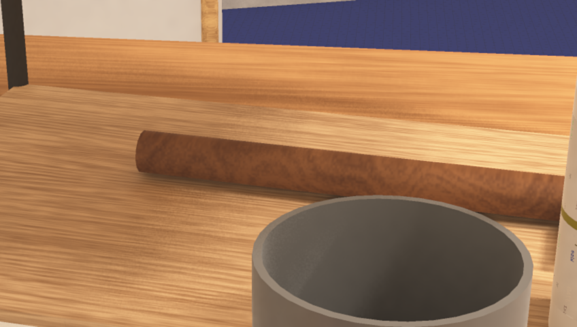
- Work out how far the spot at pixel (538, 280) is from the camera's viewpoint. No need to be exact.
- 56 cm
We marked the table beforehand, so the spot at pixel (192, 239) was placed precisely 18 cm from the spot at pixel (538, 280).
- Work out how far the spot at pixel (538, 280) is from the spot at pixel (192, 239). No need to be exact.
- 18 cm
